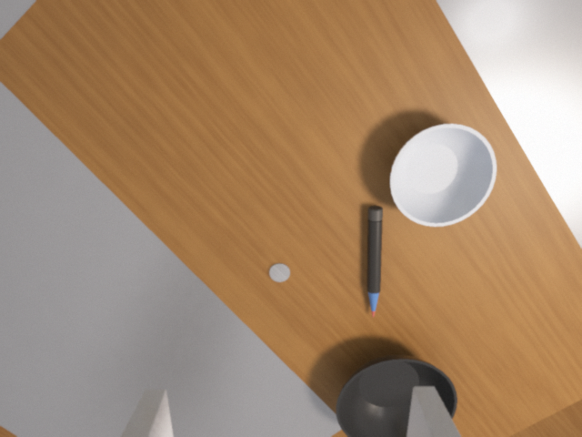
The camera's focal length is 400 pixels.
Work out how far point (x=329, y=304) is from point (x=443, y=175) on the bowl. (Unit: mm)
173
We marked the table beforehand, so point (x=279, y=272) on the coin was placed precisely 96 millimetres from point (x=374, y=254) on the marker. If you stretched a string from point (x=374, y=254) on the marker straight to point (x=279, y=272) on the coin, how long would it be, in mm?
96
